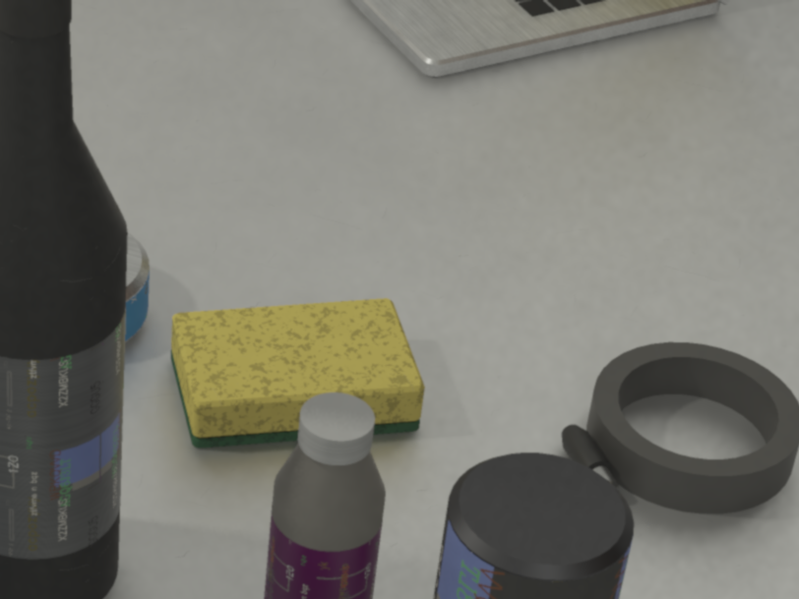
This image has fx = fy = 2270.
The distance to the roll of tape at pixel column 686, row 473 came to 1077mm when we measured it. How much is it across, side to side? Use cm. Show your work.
Distance from the camera = 107.7 cm (as stated)
Edge pixels: (591, 402), (796, 453)
Size in the image = √((796 - 591)² + (453 - 402)²) = 211 px
Physical size = distance from the camera × size in the image / focal length = 107.7 × 211 / 2270 = 10.0 cm
